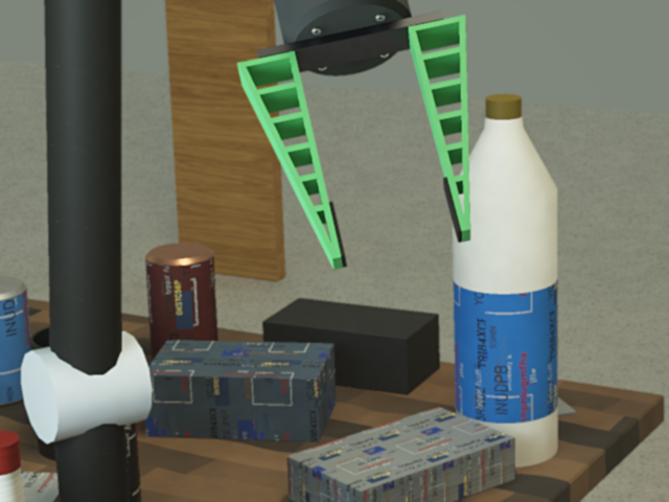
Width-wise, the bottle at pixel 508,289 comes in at 0.09 metres.
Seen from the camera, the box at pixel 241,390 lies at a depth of 1.75 metres.
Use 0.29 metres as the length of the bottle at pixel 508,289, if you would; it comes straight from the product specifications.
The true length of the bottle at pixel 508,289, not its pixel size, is 0.29 metres.
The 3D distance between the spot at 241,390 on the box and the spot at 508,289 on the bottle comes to 0.27 metres.
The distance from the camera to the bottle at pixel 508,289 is 1.67 metres.
